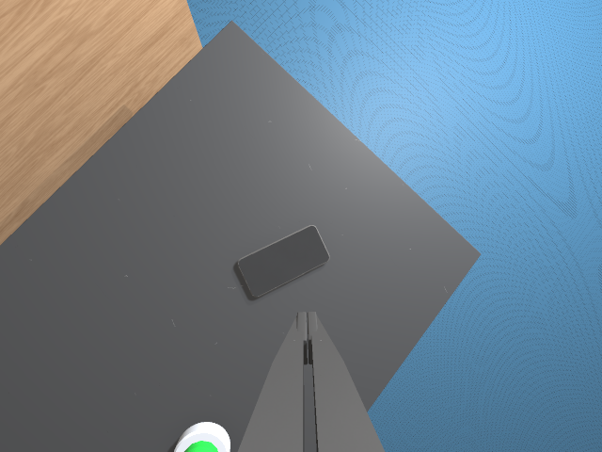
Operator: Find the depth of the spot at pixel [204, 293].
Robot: 0.429 meters
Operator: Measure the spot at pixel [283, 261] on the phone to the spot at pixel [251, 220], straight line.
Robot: 0.093 meters
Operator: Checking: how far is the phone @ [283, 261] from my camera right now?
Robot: 0.442 meters
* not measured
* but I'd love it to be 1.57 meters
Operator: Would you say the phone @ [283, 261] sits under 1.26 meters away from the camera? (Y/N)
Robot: Y
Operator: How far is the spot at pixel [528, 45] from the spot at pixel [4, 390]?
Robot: 2.44 meters
